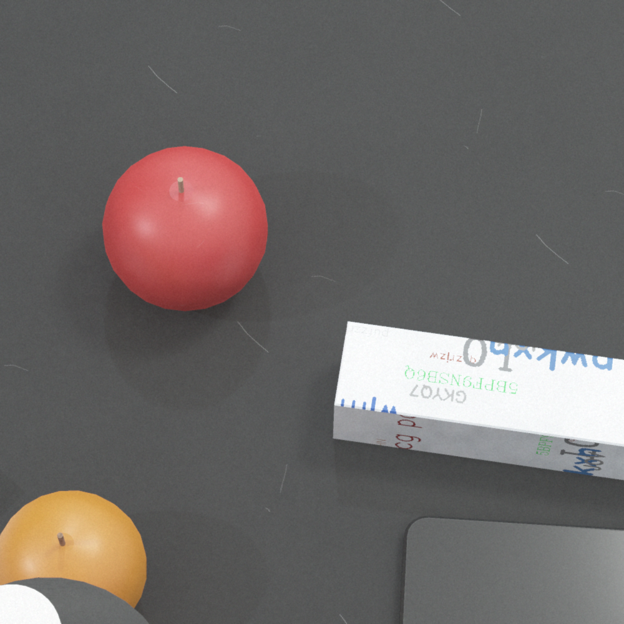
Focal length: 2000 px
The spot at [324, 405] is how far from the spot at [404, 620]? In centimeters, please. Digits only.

11

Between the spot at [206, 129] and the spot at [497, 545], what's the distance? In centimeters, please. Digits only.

26

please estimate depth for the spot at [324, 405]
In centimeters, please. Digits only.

94

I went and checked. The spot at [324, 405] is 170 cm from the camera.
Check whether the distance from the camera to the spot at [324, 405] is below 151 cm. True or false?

false

